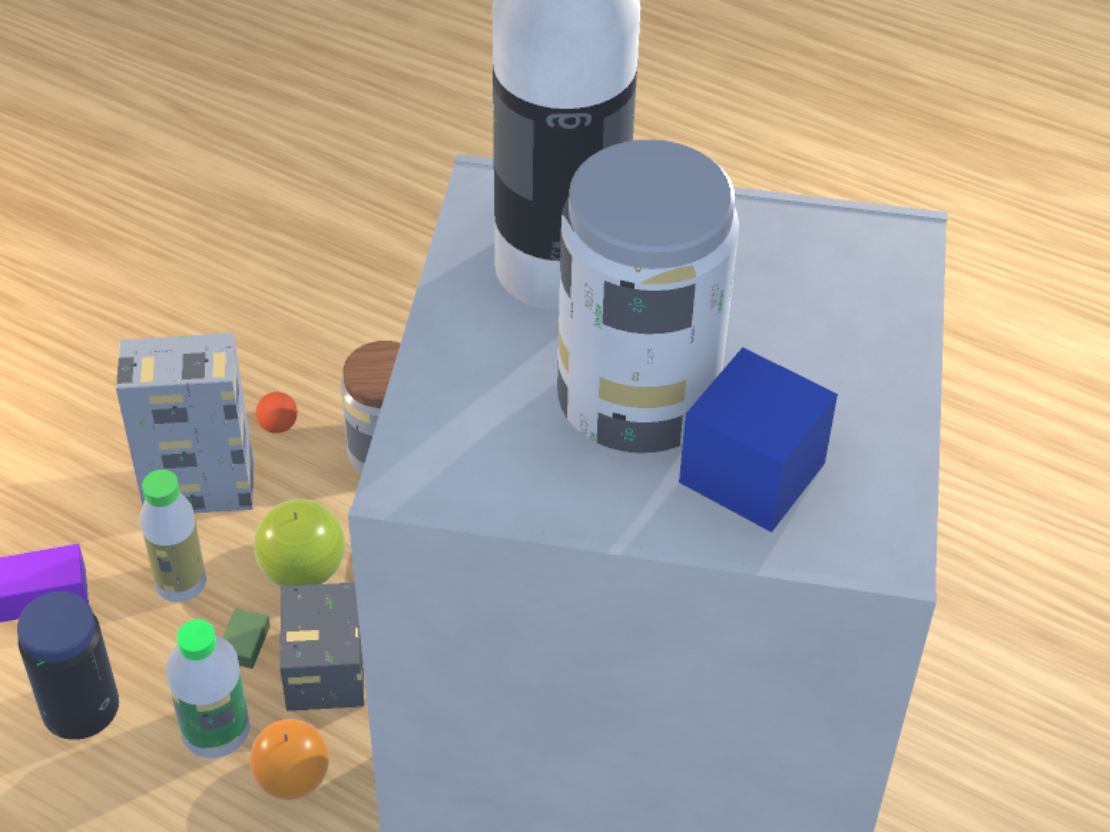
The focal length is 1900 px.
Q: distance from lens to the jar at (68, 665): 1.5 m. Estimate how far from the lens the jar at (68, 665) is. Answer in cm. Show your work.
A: Depth = 150.0 cm (your figure)
So the depth is 150.0 cm.
